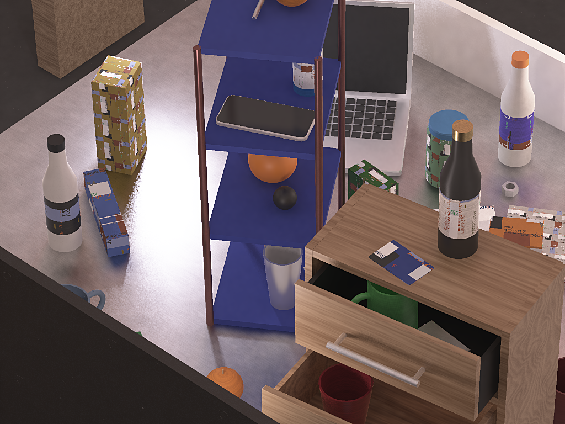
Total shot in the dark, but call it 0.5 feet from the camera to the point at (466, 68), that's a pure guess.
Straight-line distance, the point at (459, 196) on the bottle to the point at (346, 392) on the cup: 1.3 feet.
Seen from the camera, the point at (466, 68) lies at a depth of 15.8 feet.
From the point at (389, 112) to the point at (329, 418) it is 3.5 feet.
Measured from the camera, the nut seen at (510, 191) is 15 feet away.
